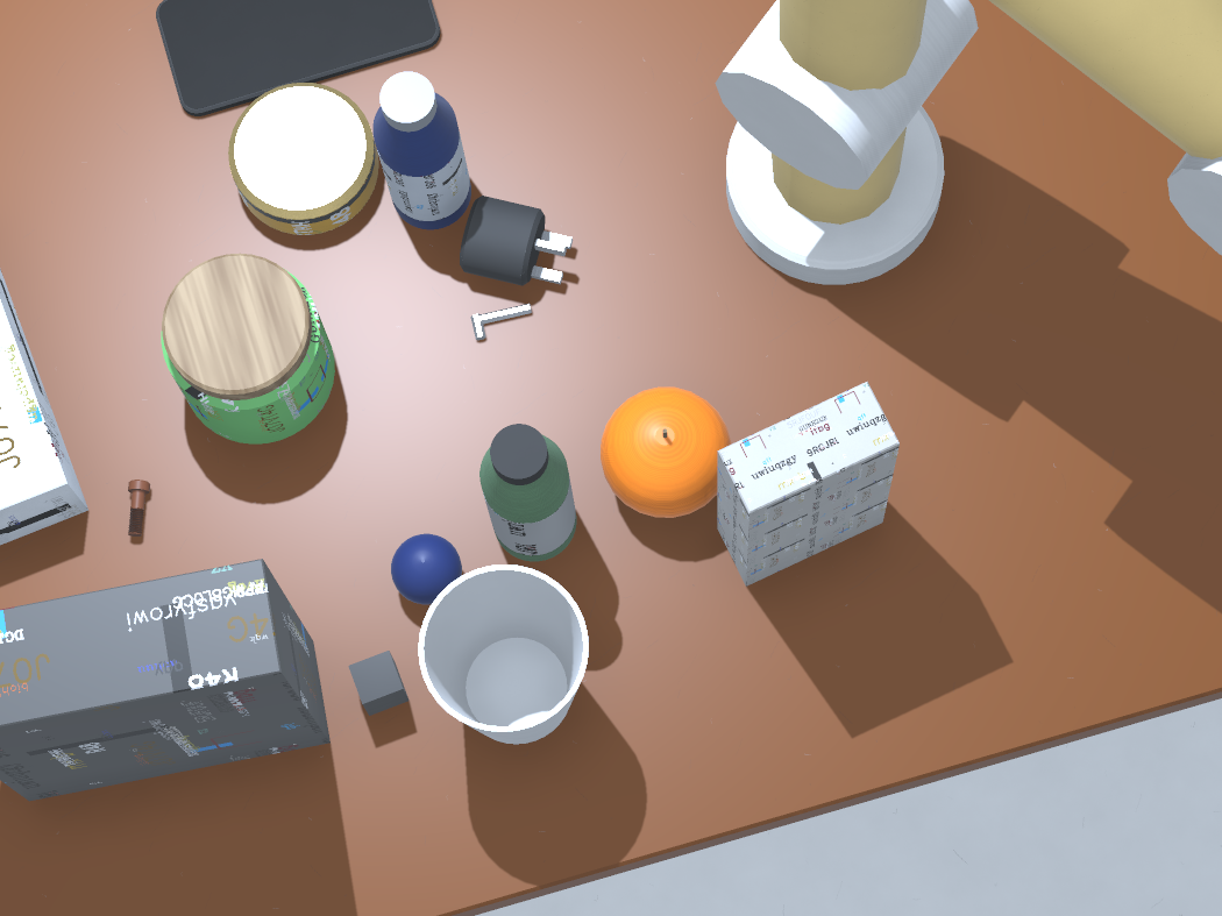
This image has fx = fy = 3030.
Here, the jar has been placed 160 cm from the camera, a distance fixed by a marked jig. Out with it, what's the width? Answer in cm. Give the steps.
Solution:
Depth ~ 160.0 cm (from the question)
Edges: (175, 378), (319, 319)
Span in the image = sqrt((319 - 175)**2 + (378 - 319)**2) = 156 px
Real span = depth * span in the image / focal length = 160.0 * 156 / 3030 = 8.2 cm
